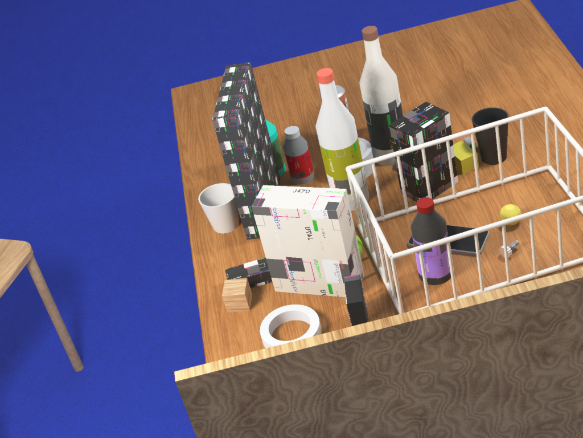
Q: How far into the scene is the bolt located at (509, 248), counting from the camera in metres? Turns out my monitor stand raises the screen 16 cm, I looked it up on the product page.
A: 1.95 m
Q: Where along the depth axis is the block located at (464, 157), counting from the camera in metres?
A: 2.17 m
